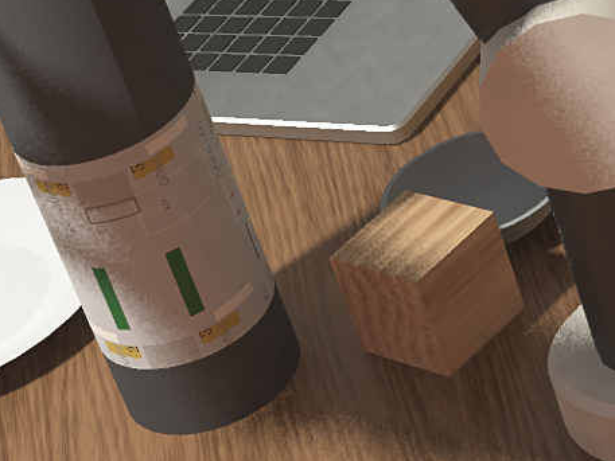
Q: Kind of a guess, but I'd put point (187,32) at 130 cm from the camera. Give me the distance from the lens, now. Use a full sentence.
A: Point (187,32) has a depth from the camera of 151.9 cm.
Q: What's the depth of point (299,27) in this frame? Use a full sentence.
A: The camera sees point (299,27) at a depth of 148 cm.
